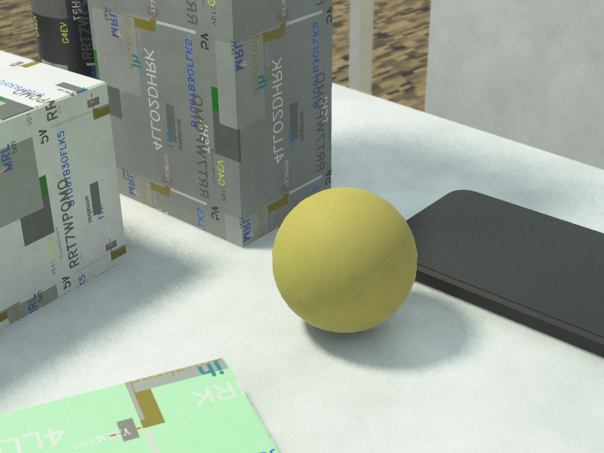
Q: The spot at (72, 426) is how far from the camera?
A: 0.286 m
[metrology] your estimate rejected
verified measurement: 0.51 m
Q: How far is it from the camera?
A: 0.51 m
